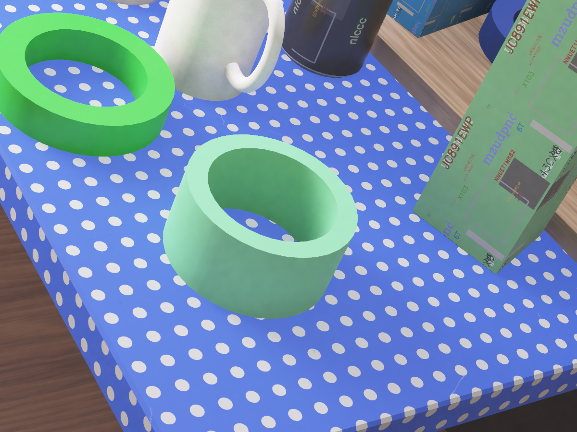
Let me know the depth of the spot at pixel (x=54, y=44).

77.8 centimetres

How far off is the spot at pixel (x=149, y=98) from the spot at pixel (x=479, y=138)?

20.1 centimetres

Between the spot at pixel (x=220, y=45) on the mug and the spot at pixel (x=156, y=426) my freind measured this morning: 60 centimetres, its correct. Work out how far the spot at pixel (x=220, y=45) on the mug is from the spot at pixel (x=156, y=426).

60 centimetres

